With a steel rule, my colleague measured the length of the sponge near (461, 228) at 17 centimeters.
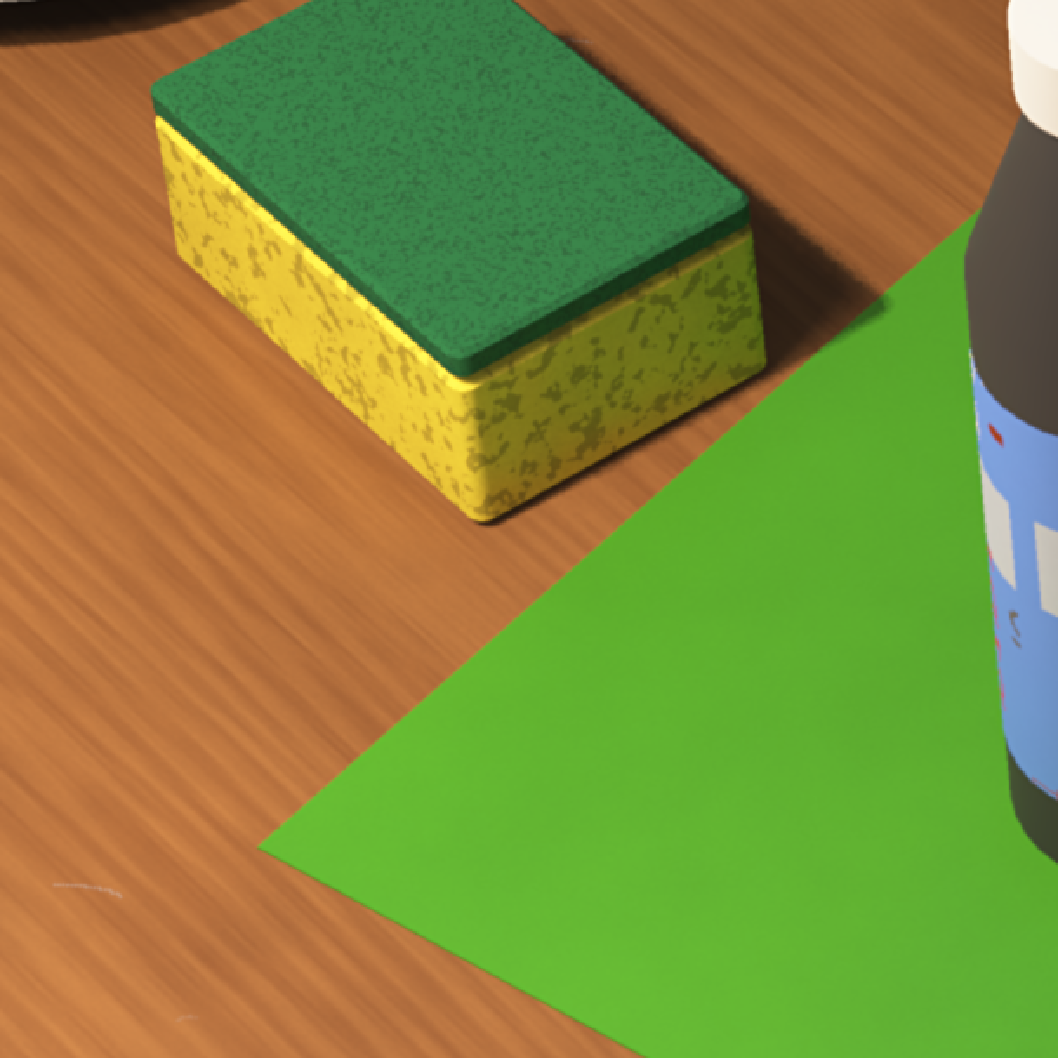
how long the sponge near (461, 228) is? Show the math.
True size ~ 17.0 cm, as given
There's nothing to calculate: the length is 17.0 cm.
